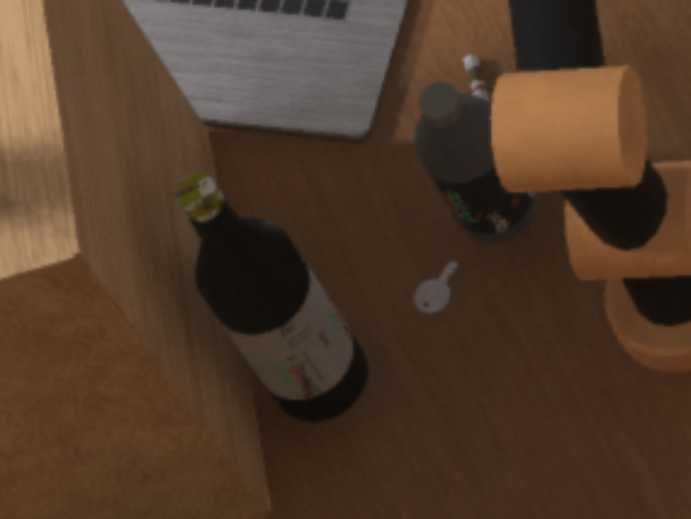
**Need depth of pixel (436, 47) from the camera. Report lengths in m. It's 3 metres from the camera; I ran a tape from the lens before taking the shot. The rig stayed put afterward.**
3 metres

